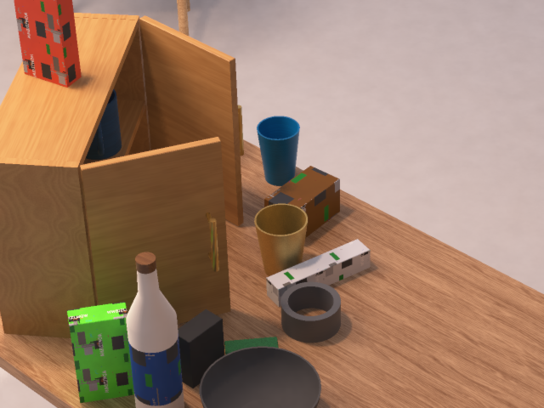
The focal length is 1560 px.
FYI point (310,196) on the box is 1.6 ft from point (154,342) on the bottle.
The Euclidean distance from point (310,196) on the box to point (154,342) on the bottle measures 1.6 ft.
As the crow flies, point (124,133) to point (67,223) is 1 ft.
